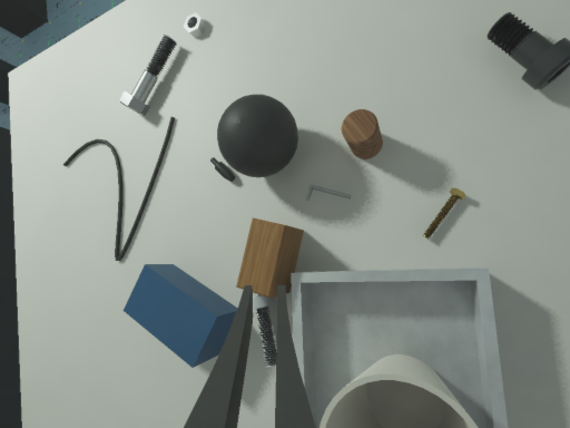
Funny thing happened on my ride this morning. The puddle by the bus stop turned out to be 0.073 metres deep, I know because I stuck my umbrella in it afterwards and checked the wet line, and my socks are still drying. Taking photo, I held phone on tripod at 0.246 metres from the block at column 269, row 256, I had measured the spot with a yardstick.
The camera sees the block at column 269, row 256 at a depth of 0.246 metres.
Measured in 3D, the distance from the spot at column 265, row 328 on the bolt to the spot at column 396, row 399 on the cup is 0.109 metres.
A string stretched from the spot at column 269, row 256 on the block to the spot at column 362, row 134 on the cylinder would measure 0.111 metres.
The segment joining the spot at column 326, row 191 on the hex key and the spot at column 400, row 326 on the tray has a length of 0.118 metres.
